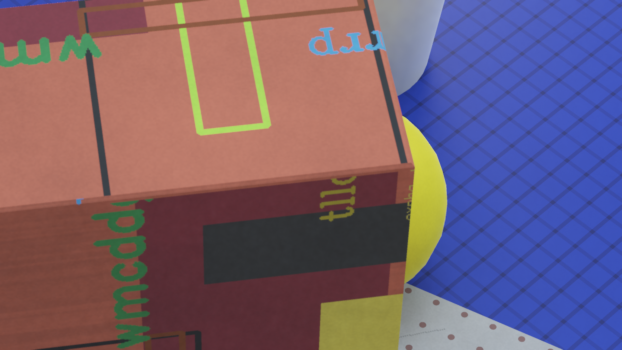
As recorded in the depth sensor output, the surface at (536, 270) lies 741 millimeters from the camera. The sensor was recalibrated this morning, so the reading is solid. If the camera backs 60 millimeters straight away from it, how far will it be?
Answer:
801 millimeters.
